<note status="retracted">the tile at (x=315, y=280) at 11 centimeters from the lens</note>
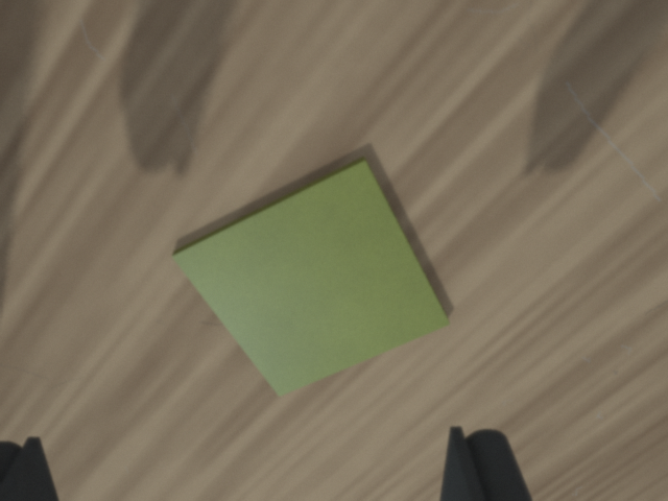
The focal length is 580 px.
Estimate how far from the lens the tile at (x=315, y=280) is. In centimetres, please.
about 12.7 cm

